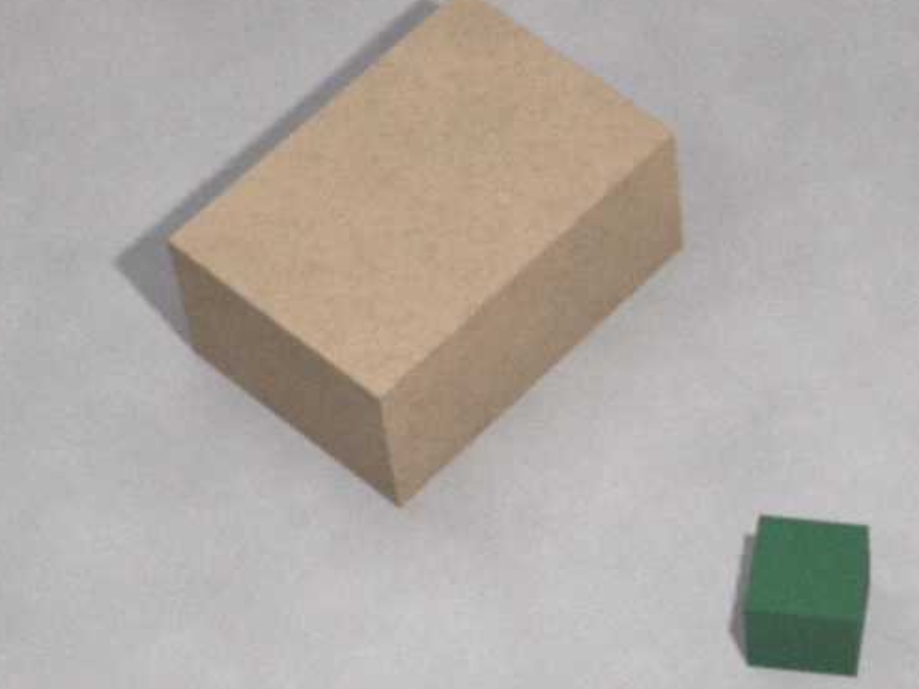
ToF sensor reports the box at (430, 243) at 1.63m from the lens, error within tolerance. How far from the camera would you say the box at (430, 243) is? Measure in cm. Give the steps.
Depth ≈ 163.0 cm (as stated)
No estimate is needed, so the answer is 163.0 cm.
